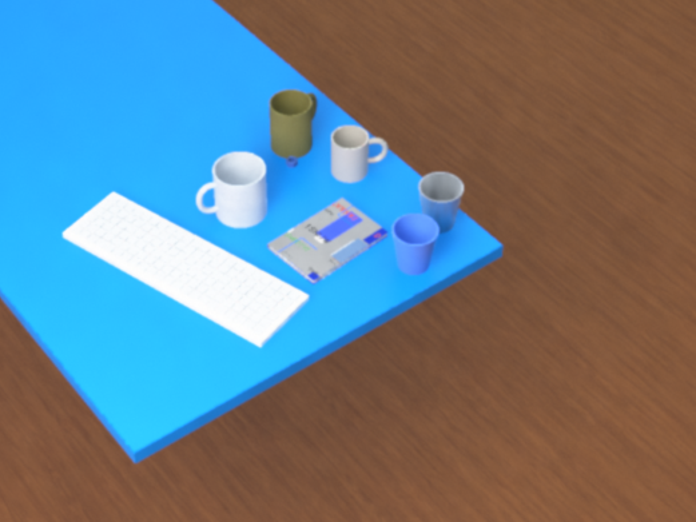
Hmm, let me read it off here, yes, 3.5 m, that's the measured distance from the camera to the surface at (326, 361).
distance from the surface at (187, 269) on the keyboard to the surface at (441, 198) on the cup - 0.47 m
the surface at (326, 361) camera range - 3.5 m
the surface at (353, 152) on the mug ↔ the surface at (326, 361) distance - 0.96 m
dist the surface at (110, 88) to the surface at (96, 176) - 0.26 m
